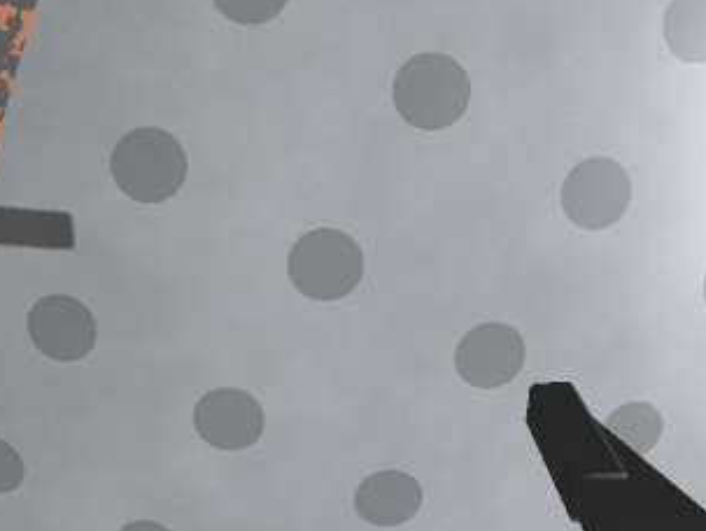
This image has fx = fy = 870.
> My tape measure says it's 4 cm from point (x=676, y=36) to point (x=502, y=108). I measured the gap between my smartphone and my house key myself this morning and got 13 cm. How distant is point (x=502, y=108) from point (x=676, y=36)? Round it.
4 cm
